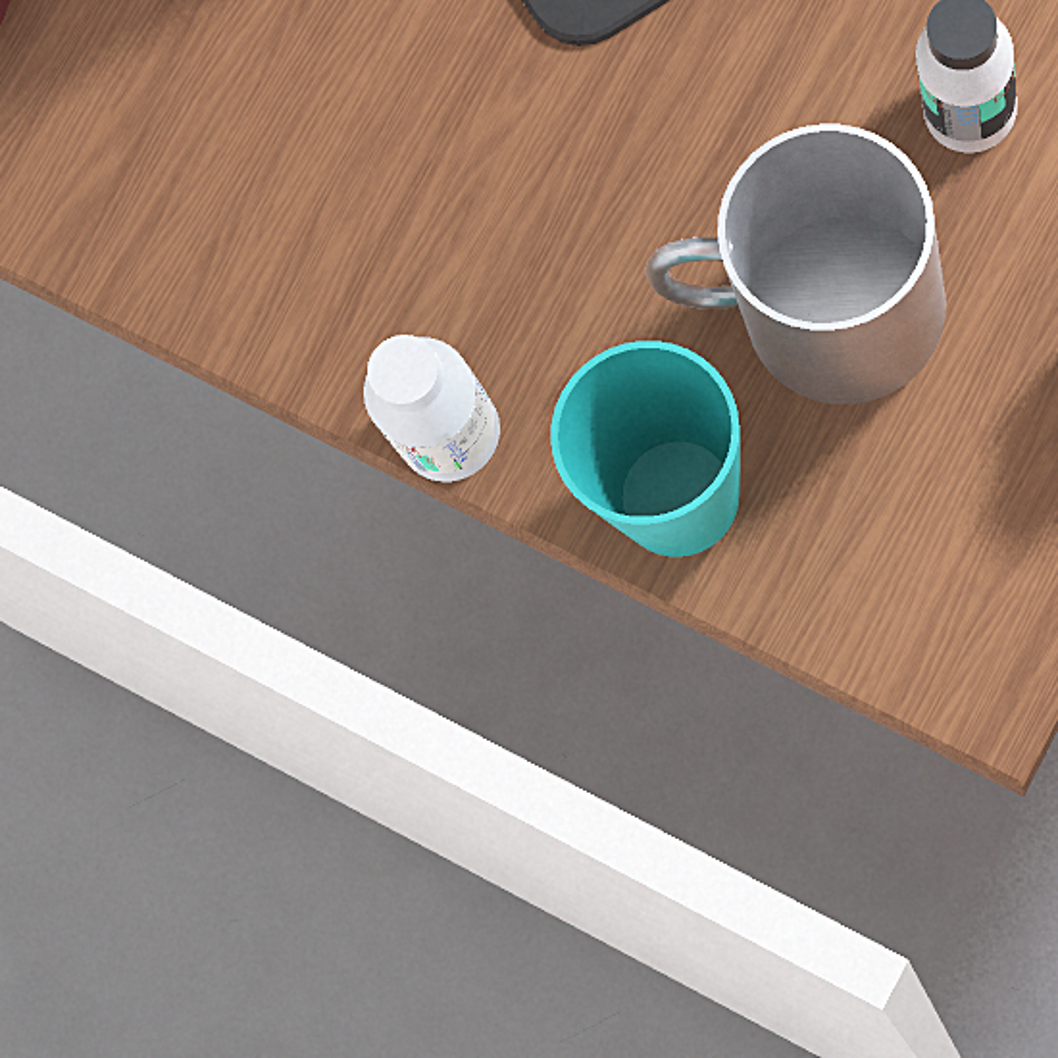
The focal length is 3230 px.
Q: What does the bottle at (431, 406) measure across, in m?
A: 0.04
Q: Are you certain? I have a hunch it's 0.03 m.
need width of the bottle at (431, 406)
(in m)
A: 0.04
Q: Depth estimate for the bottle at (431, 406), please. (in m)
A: 1.36
